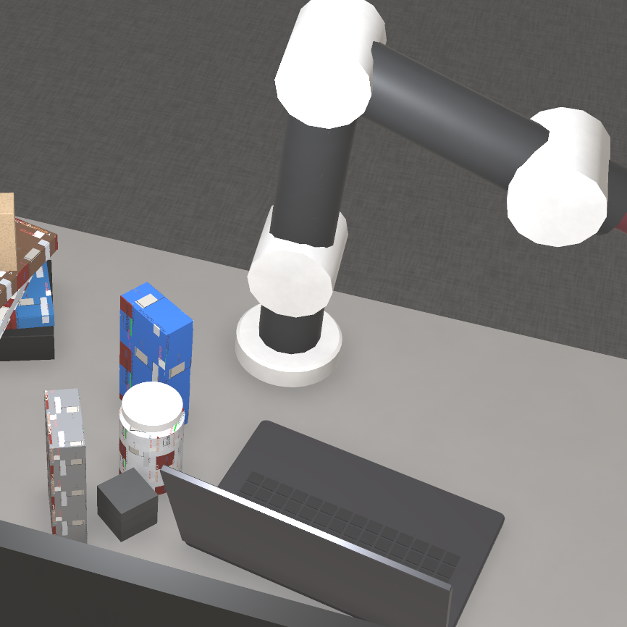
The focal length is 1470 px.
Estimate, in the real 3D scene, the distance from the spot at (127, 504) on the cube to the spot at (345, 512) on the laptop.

about 0.8 feet

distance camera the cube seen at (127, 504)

about 5.4 feet

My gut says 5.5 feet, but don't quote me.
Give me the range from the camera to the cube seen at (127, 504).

about 5.4 feet

